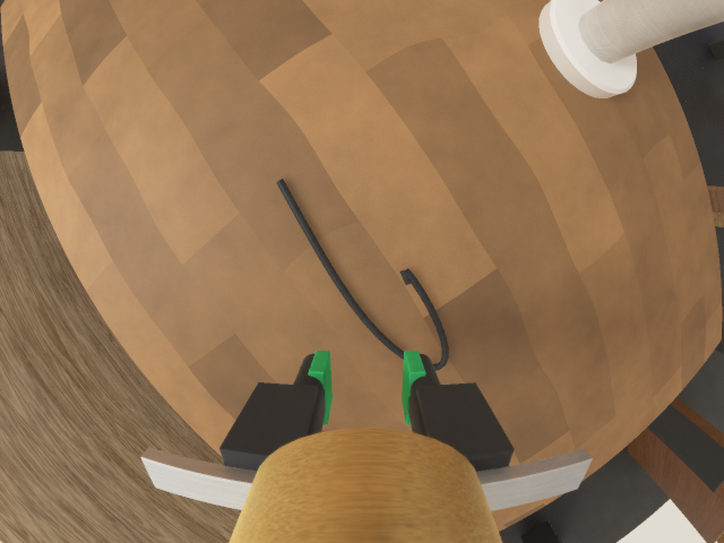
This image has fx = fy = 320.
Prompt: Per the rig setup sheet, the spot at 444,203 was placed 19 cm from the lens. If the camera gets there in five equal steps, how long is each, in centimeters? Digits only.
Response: 3.8

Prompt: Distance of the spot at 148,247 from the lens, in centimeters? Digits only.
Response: 19.3

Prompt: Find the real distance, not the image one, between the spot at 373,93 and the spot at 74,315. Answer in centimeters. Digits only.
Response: 62.2

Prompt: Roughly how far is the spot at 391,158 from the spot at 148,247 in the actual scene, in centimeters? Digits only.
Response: 17.9

